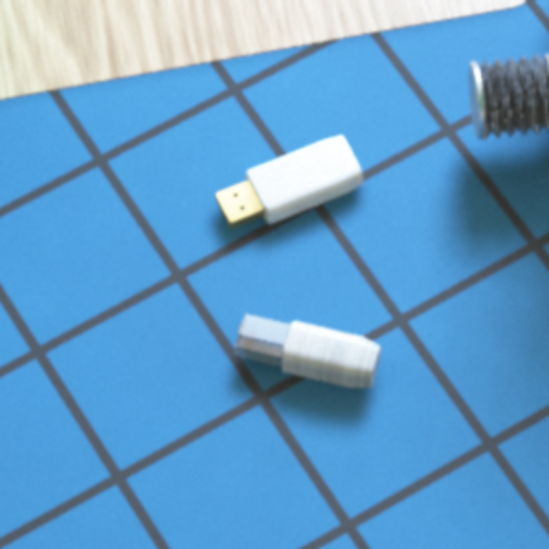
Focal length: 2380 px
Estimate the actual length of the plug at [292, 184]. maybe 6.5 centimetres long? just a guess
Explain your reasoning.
Depth ≈ 76.1 cm
Edges: (223, 211), (354, 159)
Apparent span = √((354 − 223)² + (211 − 159)²) = 141 px
Real span = depth × apparent span / focal length = 76.1 × 141 / 2380 = 4.5 cm
